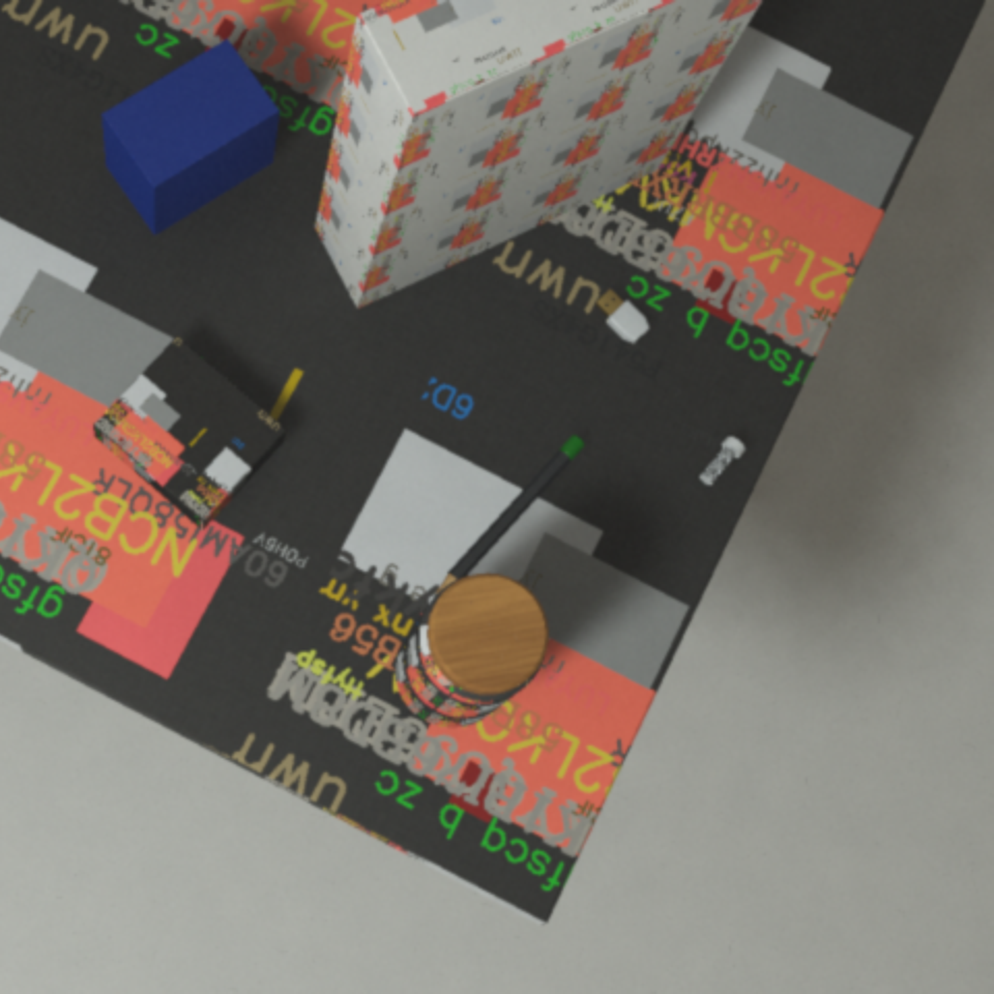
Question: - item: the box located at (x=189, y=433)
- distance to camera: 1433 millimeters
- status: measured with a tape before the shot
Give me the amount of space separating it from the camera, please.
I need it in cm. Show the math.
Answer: Distance from the camera ≈ 143.3 cm (your figure)
So the depth is 143.3 cm.
